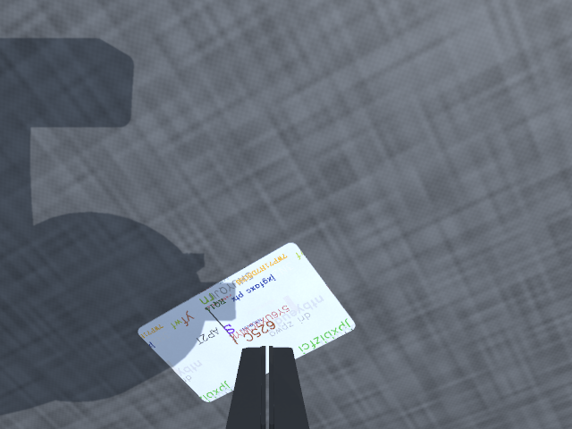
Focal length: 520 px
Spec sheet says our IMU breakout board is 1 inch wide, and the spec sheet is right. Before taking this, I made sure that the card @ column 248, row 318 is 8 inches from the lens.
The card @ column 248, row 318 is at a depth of 8 inches.
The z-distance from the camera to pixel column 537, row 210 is 7 inches.
